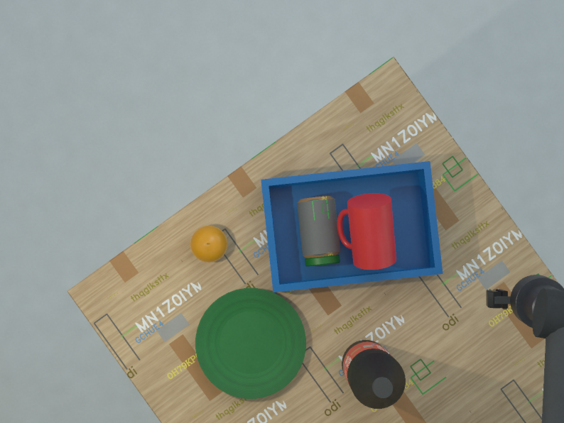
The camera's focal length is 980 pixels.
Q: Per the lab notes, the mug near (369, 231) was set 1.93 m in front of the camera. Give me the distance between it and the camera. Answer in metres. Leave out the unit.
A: 1.93
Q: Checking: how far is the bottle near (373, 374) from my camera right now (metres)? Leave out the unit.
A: 1.76
